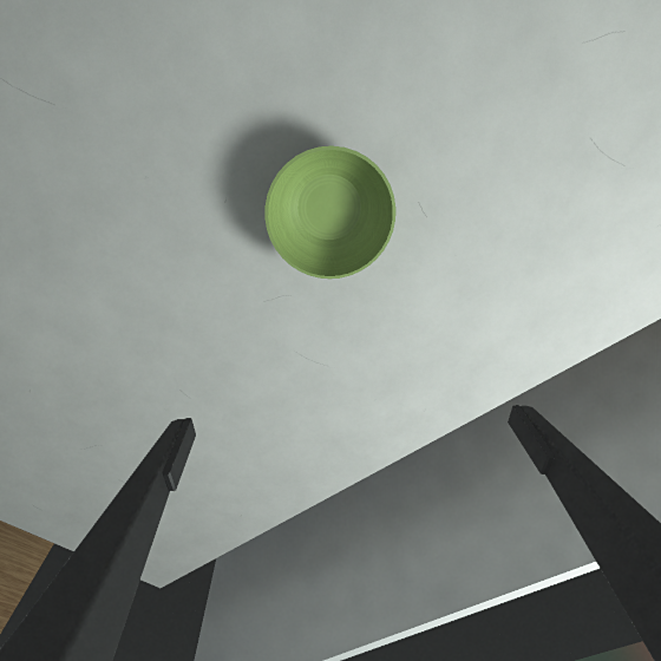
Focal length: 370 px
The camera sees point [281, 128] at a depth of 13.6 inches.
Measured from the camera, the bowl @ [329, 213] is 15.1 inches away.
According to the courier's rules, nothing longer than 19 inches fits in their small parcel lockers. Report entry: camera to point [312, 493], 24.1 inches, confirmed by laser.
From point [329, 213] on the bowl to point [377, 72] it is 4.8 inches.
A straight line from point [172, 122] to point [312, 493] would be 21.6 inches long.
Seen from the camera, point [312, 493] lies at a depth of 24.1 inches.
